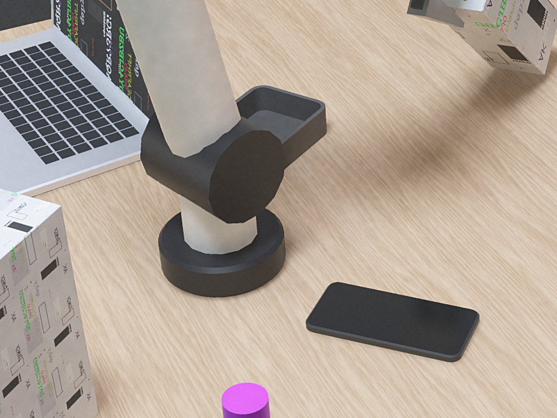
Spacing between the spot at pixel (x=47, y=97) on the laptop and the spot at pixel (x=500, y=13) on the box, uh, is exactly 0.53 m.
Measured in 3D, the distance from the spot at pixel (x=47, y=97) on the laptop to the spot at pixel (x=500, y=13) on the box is 0.53 m.
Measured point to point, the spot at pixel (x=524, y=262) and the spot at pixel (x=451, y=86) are 0.35 m apart.
